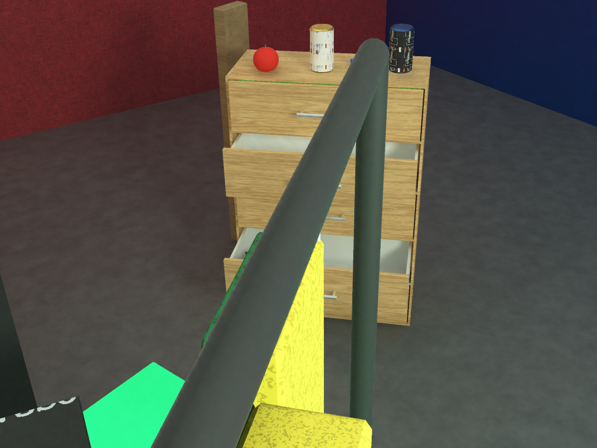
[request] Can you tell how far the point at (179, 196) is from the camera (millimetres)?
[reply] Approximately 3108mm.
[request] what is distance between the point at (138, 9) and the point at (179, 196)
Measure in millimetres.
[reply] About 1243mm, straight-line.
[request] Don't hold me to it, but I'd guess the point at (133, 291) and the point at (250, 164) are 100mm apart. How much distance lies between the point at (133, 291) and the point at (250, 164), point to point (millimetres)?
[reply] 781mm or so.
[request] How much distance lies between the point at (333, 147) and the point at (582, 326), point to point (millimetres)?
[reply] ~2246mm
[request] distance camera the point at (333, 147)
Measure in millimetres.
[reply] The depth is 284mm.
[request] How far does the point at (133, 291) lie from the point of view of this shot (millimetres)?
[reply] Depth: 2518mm.
